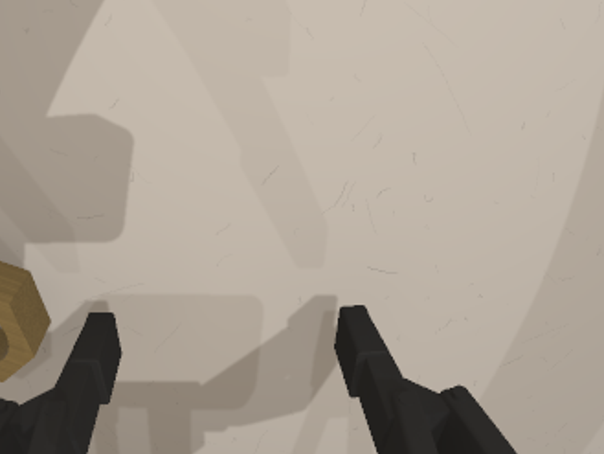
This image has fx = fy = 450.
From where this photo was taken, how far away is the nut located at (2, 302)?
0.116 m
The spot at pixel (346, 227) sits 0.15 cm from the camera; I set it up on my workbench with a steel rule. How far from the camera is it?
That 0.15 cm doesn't fit this picture. I'd estimate 0.147 m.
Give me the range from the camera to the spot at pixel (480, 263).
0.162 m
